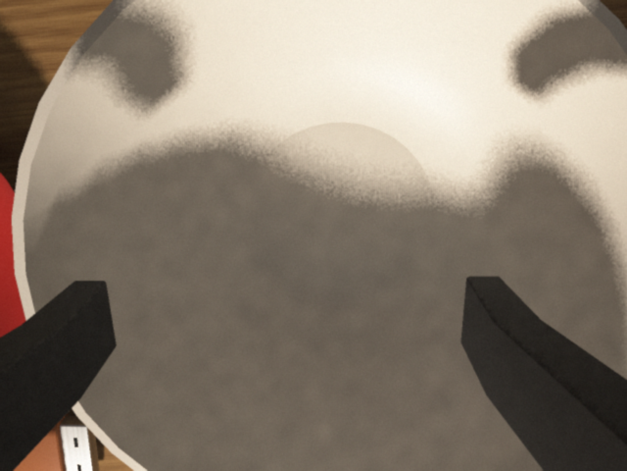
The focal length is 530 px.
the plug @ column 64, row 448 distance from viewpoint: 23 cm
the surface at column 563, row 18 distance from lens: 13 cm
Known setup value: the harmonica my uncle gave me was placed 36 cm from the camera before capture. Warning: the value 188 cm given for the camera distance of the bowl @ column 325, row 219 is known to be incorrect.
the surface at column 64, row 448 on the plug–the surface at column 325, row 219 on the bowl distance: 15 cm
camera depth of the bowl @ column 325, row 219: 21 cm
